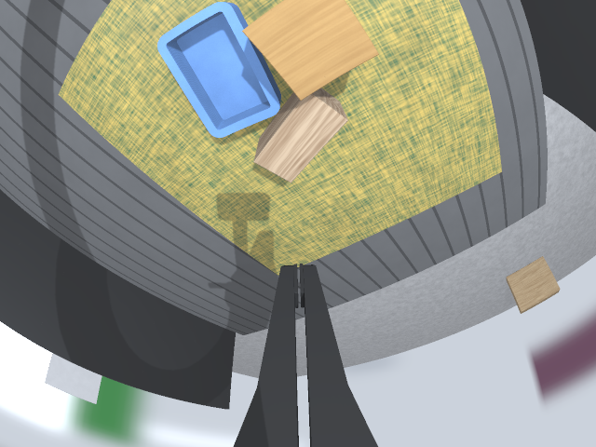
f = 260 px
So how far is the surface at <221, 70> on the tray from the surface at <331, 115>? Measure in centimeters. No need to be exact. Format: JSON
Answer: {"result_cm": 10}
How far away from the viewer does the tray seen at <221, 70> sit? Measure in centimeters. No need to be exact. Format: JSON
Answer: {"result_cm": 19}
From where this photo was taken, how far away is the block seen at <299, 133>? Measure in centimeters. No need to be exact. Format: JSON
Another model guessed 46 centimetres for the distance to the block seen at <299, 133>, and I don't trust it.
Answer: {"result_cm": 19}
